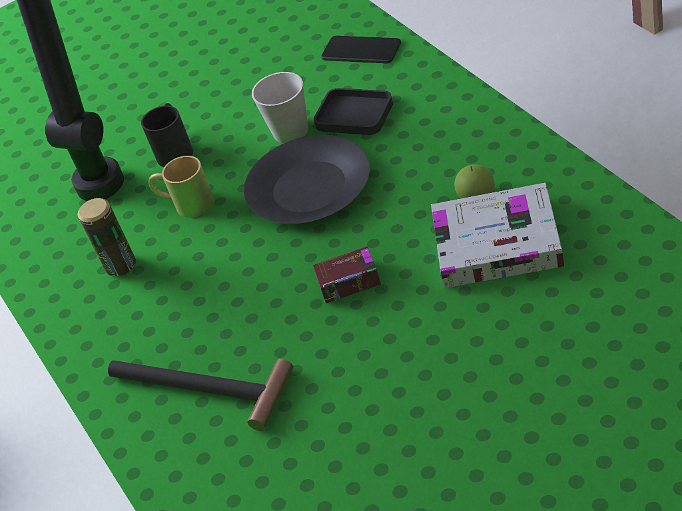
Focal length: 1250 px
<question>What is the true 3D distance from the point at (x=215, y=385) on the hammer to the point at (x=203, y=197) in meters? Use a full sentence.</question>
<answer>A string stretched from the point at (x=215, y=385) on the hammer to the point at (x=203, y=197) would measure 0.41 m.</answer>
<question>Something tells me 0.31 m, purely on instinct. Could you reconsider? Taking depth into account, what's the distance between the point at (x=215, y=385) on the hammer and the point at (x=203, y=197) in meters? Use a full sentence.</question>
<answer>The 3D distance between the point at (x=215, y=385) on the hammer and the point at (x=203, y=197) comes to 0.41 m.</answer>
